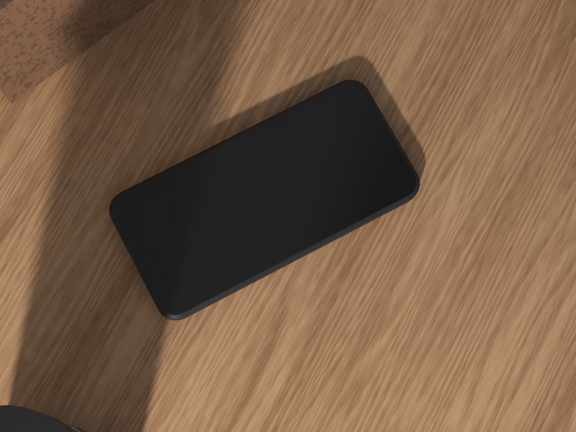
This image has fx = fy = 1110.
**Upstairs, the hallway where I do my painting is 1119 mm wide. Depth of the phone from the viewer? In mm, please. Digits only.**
542

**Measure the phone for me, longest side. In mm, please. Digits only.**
142

